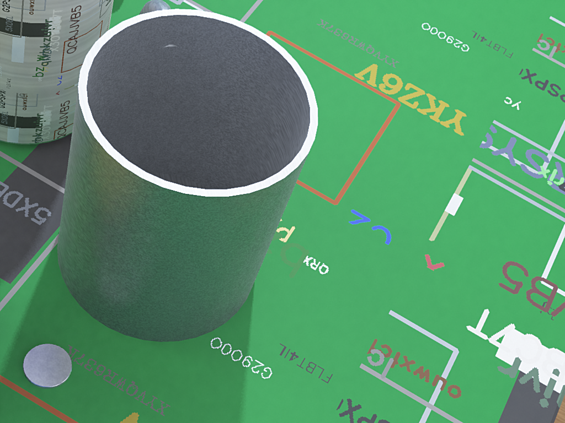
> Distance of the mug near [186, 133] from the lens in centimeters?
Approximately 49.4 centimetres
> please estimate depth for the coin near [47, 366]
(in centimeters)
Approximately 45.2 centimetres
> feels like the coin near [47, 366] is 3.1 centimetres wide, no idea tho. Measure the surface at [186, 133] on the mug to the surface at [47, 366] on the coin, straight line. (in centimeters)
Approximately 12.2 centimetres
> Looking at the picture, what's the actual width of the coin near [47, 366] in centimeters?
Approximately 2 centimetres
